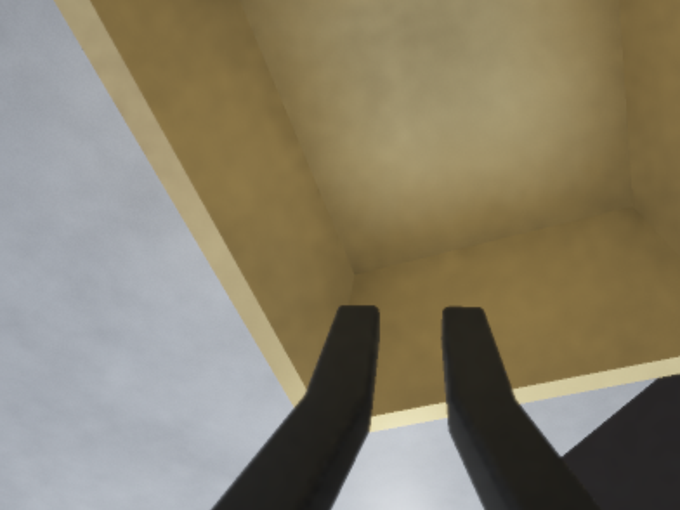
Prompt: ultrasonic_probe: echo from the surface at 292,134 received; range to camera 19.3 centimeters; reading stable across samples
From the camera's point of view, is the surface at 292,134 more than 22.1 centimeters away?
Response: Nope

